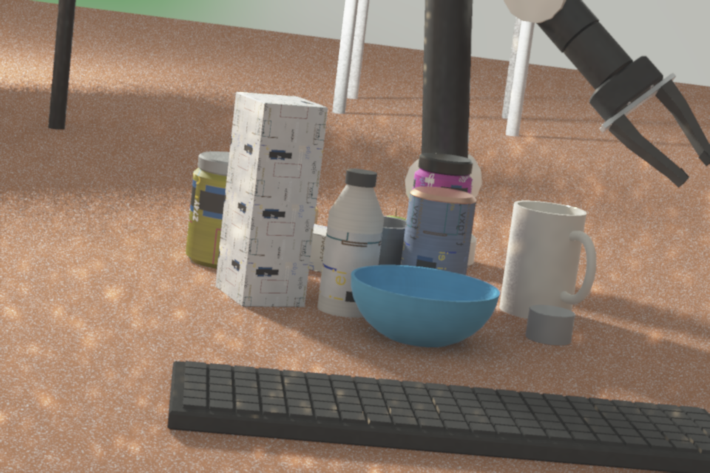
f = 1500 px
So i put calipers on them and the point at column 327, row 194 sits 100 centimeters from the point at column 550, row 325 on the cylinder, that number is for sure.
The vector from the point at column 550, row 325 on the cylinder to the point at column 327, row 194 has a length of 100 centimeters.
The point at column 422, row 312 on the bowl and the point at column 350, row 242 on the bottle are 18 centimeters apart.
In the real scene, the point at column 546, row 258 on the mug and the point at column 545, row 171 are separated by 155 centimeters, point to point.
